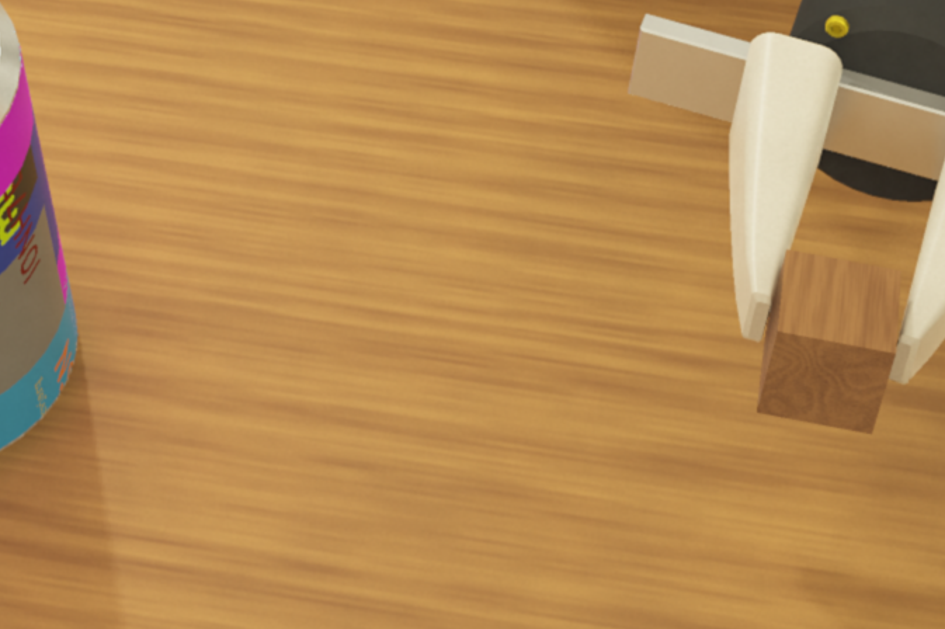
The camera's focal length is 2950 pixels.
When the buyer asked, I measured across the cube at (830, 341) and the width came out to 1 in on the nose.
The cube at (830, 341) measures 1 in across.
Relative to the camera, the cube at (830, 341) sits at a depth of 21.8 in.
